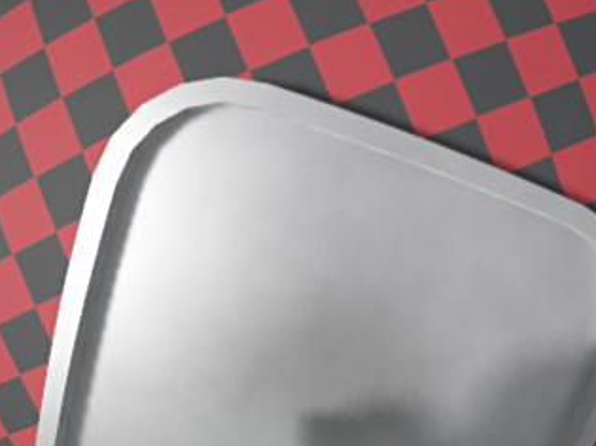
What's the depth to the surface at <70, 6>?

5.8 inches

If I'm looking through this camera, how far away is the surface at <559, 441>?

5.9 inches

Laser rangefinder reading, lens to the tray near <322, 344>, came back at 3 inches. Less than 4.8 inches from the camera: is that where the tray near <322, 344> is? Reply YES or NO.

YES

